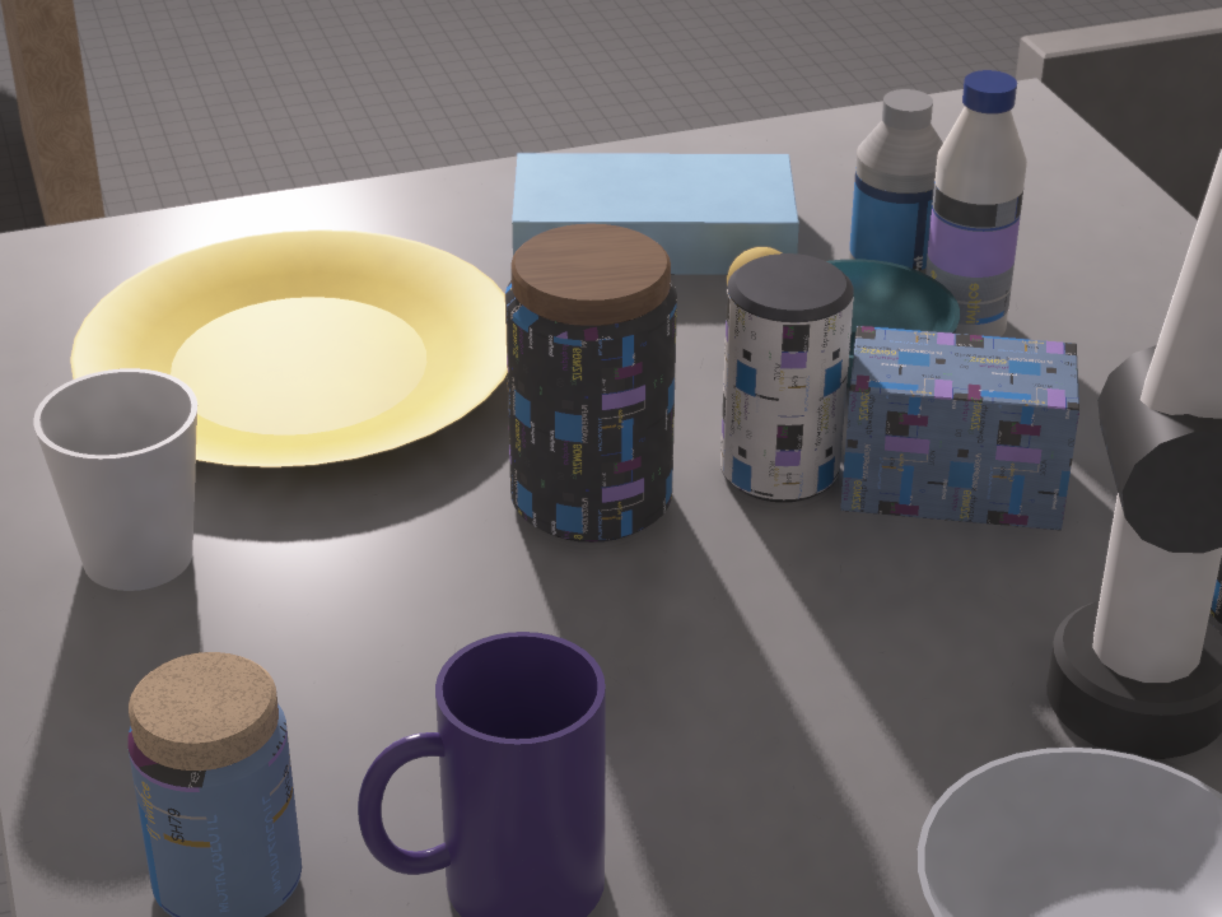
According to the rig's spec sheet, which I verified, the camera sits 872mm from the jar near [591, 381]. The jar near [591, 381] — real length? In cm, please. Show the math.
Depth = 87.2 cm (your figure)
Edge pixels: (591, 224), (591, 541)
Apparent span = 541 − 224 = 317 px
Focal length ≈ 2190 px
True span = depth × apparent span / focal length = 87.2 × 317 / 2190 = 12.6 cm
